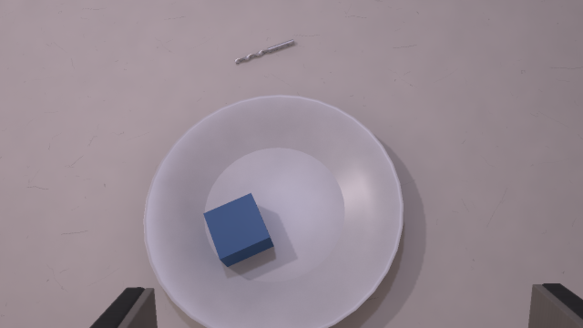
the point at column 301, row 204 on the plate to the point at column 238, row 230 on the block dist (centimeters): 6.1
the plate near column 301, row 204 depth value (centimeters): 36
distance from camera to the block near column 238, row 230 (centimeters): 32.8
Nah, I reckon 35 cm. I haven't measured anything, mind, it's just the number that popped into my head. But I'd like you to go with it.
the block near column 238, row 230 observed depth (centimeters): 32.8
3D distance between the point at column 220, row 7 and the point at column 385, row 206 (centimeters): 28.9
